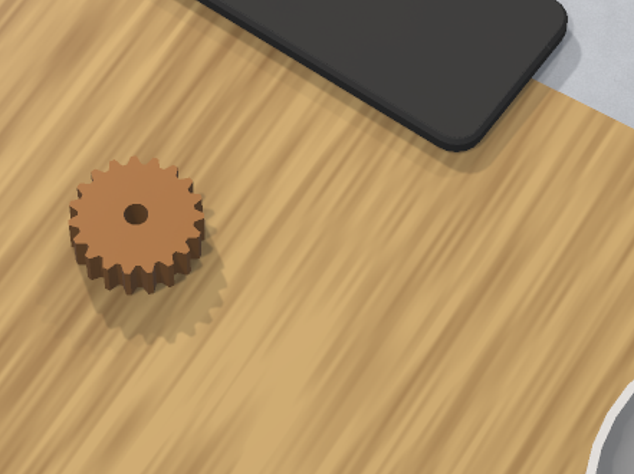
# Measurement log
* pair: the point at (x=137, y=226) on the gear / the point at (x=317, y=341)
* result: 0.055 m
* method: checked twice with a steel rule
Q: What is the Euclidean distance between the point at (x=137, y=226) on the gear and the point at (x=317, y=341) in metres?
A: 0.055m
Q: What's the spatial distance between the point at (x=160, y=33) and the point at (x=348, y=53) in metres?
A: 0.053m
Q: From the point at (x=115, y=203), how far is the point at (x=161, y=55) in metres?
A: 0.056m
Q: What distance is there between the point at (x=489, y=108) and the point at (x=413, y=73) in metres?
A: 0.023m
